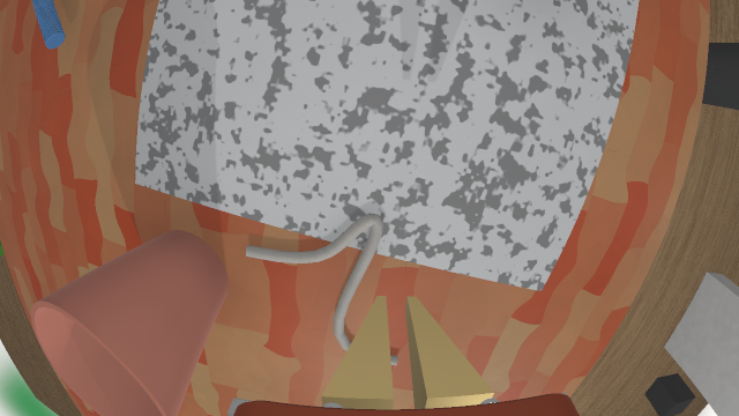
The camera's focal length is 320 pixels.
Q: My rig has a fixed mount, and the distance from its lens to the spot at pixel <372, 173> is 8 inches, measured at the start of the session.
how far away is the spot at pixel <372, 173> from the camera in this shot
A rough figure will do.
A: 8 inches
